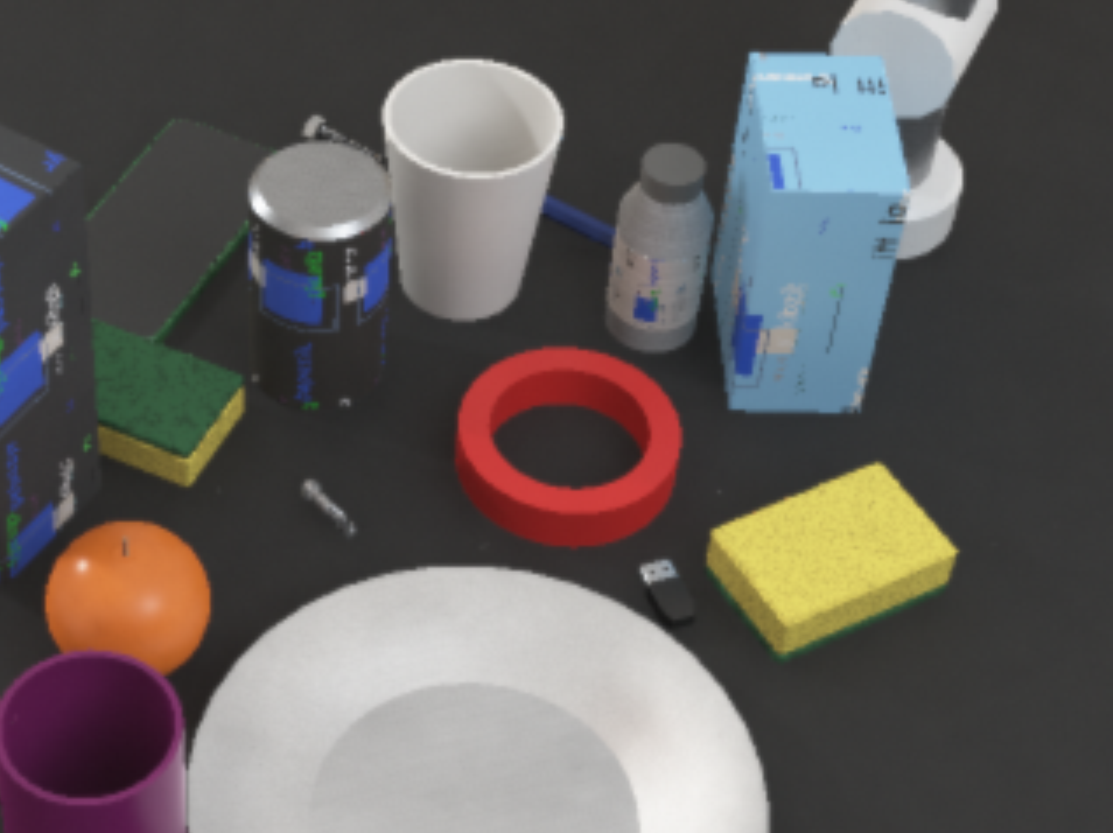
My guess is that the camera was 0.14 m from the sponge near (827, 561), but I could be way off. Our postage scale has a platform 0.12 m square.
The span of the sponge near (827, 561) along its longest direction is 0.1 m.
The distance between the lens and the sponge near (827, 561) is 1.17 m.
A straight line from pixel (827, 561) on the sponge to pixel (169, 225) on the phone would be 0.38 m long.
